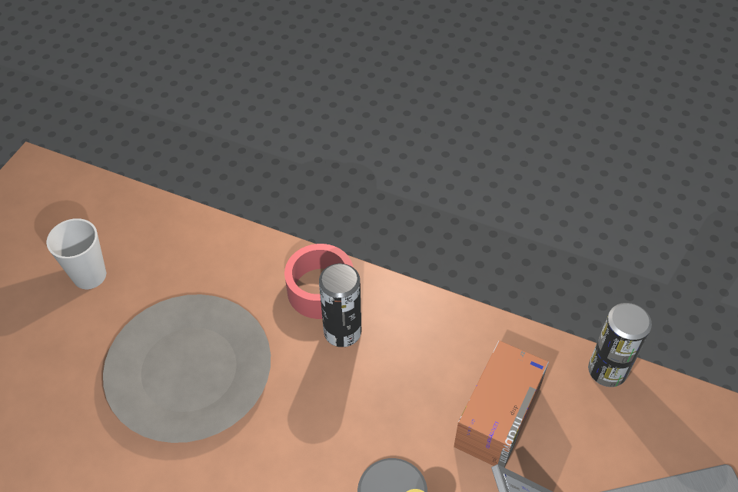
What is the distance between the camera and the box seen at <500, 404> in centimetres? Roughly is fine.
107 cm
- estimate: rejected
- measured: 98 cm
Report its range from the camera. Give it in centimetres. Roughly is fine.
98 cm
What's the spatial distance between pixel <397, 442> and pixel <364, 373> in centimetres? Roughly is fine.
10 cm
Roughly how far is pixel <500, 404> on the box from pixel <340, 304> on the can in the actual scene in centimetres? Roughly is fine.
22 cm
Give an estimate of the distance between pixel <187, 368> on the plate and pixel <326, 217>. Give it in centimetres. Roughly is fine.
122 cm
